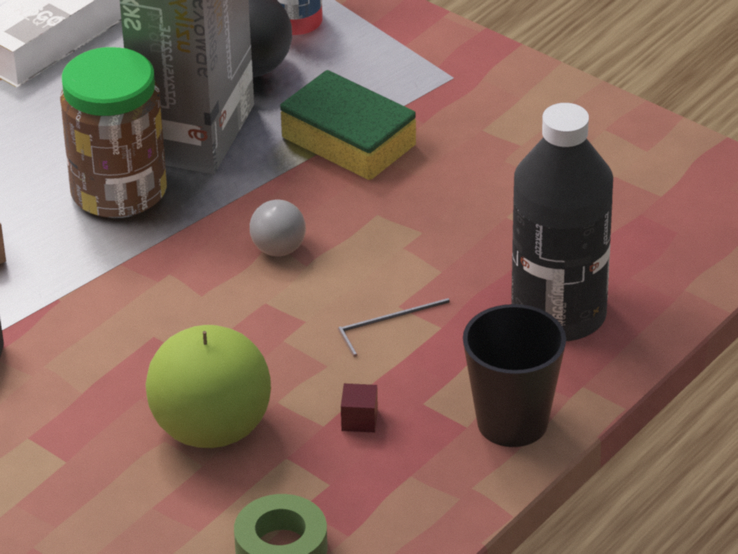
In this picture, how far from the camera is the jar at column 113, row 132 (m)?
2.01 m
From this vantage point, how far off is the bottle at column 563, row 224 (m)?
1.9 m
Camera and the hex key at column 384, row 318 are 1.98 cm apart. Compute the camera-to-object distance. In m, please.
About 1.98 m, going by the photo. Is 1.98 cm a typo?
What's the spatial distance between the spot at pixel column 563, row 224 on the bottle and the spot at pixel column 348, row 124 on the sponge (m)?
0.26 m
